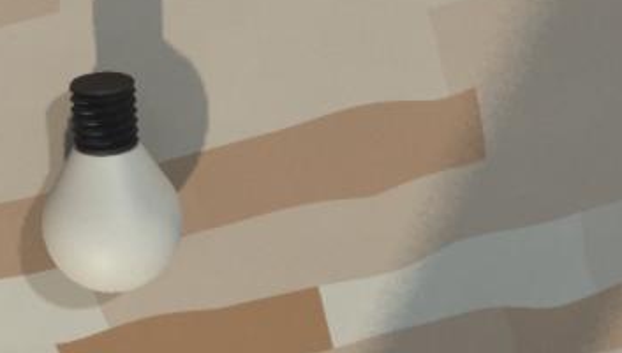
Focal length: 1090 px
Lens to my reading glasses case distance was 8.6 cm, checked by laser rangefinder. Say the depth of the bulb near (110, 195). 21.8 cm.
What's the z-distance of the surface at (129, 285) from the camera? 22.6 cm.
